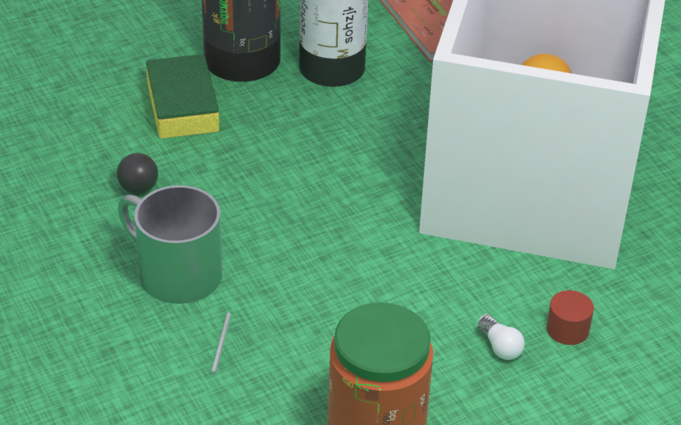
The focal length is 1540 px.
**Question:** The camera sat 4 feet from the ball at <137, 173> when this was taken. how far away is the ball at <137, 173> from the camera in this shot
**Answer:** The depth of the ball at <137, 173> is 4 feet.

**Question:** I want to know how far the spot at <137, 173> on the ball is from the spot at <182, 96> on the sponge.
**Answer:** The straight-line distance between the spot at <137, 173> on the ball and the spot at <182, 96> on the sponge is 0.3 feet.

